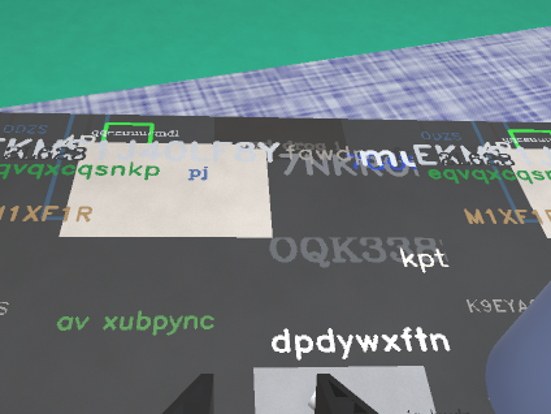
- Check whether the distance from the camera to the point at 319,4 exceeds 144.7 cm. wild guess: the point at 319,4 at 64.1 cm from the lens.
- Yes.
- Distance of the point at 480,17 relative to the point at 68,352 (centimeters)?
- 225.2 cm.
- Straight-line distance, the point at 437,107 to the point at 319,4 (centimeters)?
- 189.2 cm.
